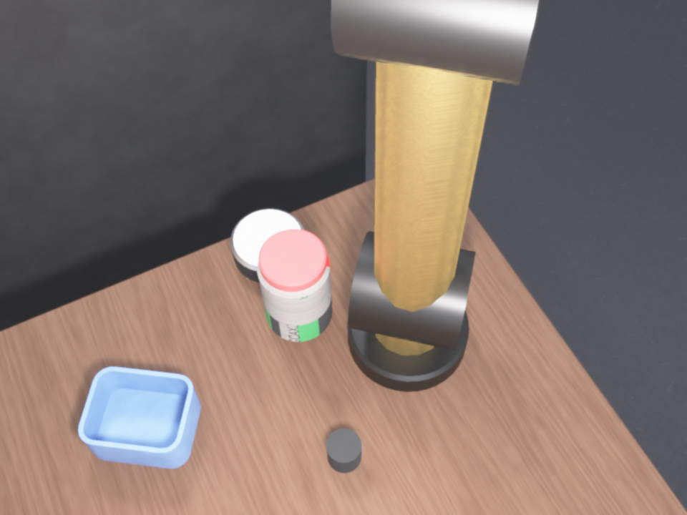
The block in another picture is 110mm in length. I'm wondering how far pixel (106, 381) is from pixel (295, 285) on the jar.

225mm

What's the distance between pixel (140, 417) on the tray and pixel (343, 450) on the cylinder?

217mm

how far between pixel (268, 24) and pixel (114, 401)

483mm

